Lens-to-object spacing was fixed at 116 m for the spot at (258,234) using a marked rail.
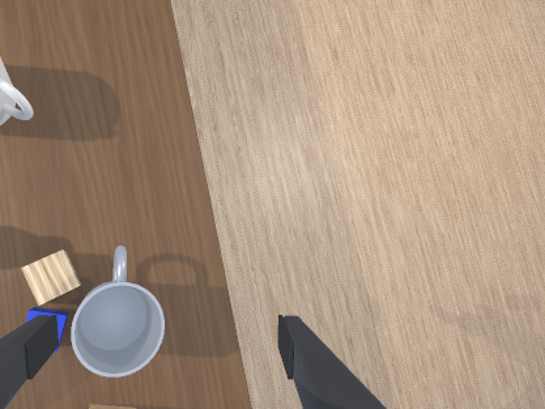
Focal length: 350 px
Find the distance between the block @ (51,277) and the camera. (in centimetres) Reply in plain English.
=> 32.1 centimeters from the camera.
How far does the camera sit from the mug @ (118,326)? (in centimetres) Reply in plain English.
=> Maybe 37.5 centimeters.
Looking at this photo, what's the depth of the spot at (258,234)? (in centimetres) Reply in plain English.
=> It looks closer to 116 centimeters, so I'd double-check that 116 m.
